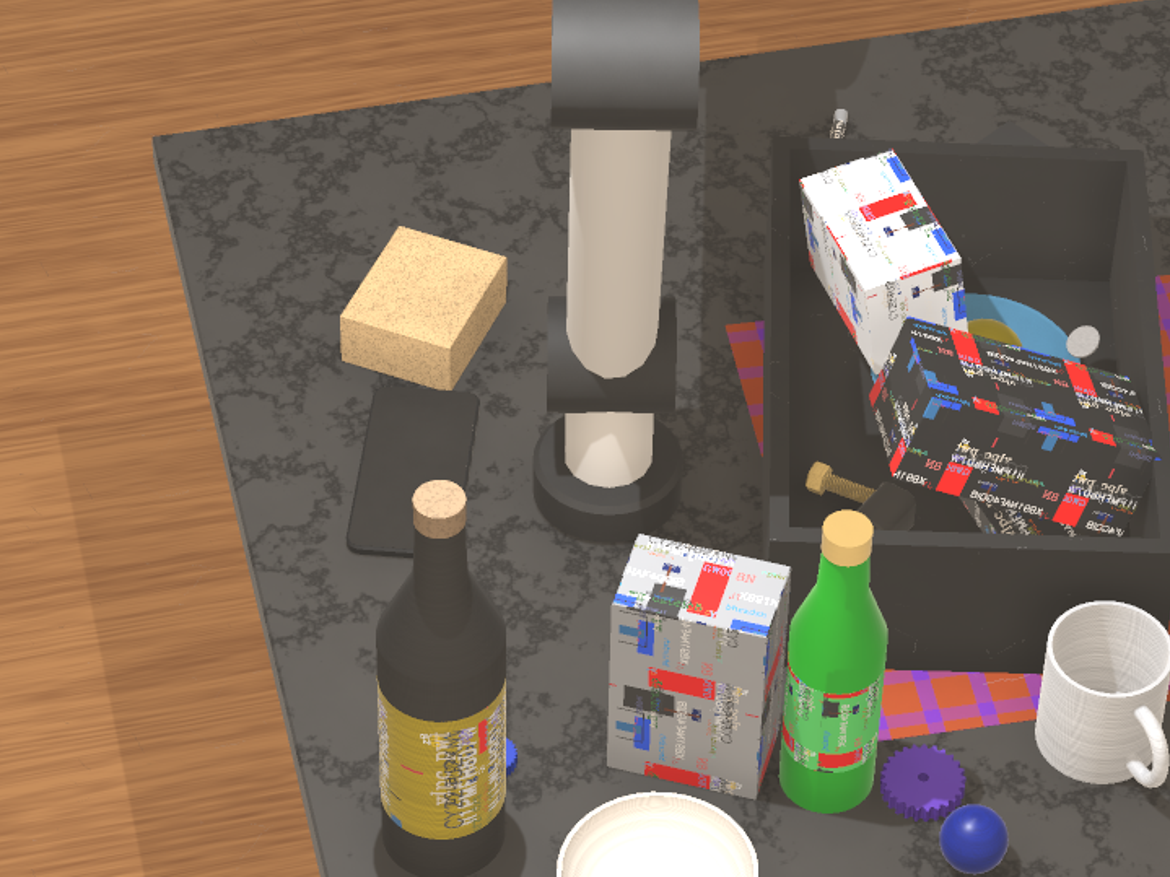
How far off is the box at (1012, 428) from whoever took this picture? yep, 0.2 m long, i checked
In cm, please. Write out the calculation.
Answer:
Physical size ≈ 20.0 cm (given)
Edge pixels: (872, 389), (1151, 467)
Size in the image = √((1151 - 872)² + (467 - 389)²) = 290 px
Focal length ≈ 4050 px
Distance from the camera = focal length × physical size / size in the image = 4050 × 20.0 / 290 = 279.3 cm
